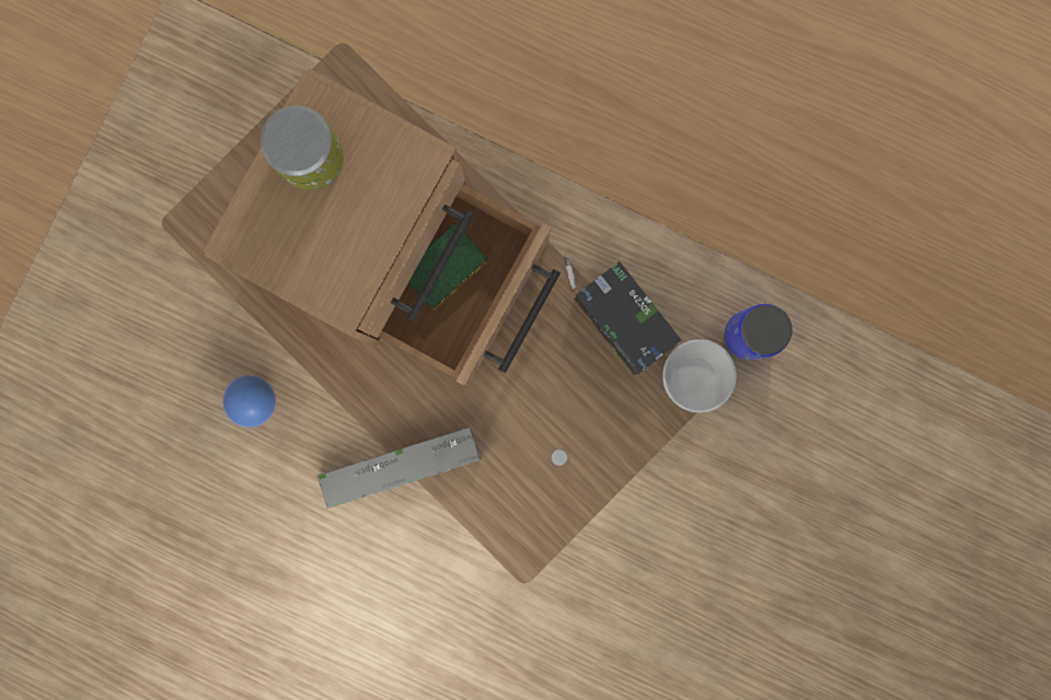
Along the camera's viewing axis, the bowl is 1.83 metres out.
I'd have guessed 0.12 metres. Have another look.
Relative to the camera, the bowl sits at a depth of 1.83 metres.
